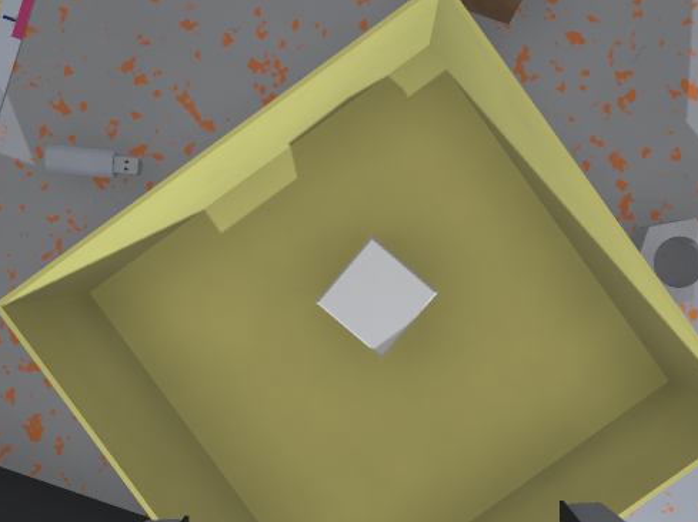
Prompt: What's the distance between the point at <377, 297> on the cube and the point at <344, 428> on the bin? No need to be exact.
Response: 8 centimetres

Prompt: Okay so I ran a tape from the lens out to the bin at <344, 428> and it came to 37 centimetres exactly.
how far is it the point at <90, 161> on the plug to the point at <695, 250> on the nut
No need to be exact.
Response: 29 centimetres

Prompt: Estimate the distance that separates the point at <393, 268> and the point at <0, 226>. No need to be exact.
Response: 20 centimetres

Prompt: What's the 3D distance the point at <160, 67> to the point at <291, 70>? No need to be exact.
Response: 7 centimetres

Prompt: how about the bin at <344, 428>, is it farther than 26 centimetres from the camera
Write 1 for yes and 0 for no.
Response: 1

